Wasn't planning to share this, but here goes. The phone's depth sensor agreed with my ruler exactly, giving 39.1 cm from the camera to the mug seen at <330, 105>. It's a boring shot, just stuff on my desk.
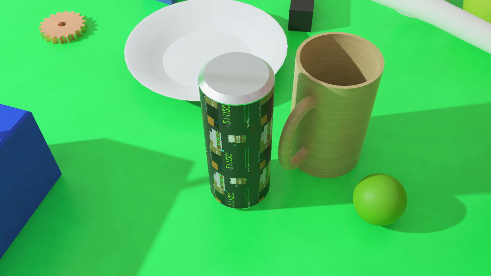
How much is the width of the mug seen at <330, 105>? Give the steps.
Distance from the camera = 39.1 cm (given)
Opposite edges: (292, 95), (371, 114)
Span in the image = √((371 - 292)² + (114 - 95)²) = 81 px
Focal length ≈ 480 px
Physical span = distance from the camera × span in the image / focal length = 39.1 × 81 / 480 = 6.6 cm
